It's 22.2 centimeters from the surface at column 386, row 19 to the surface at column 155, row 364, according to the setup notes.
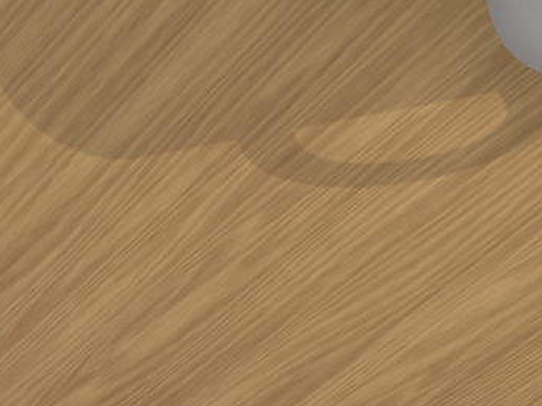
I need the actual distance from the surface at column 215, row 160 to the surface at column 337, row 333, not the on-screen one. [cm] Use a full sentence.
A straight line from the surface at column 215, row 160 to the surface at column 337, row 333 would be 11.7 centimeters long.
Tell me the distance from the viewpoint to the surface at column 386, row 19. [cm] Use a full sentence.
The surface at column 386, row 19 is at a depth of 20.2 centimeters.
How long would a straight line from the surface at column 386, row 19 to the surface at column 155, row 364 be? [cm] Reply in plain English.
Straight-line distance, the surface at column 386, row 19 to the surface at column 155, row 364: 22.2 centimeters.
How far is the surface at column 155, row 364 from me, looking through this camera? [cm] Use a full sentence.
The surface at column 155, row 364 is at a depth of 28.6 centimeters.
